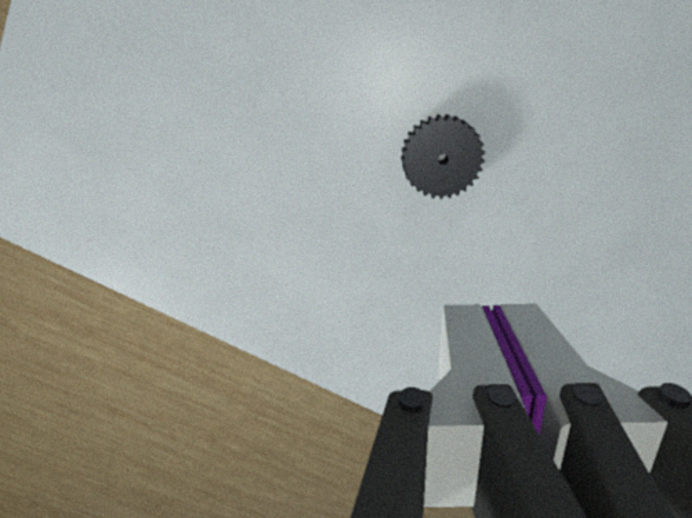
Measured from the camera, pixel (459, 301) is 322 mm away.
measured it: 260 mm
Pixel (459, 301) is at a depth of 260 mm.
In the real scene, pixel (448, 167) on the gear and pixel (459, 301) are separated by 92 mm, point to point.
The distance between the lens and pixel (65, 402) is 1393 mm.
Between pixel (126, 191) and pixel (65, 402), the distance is 1448 mm.
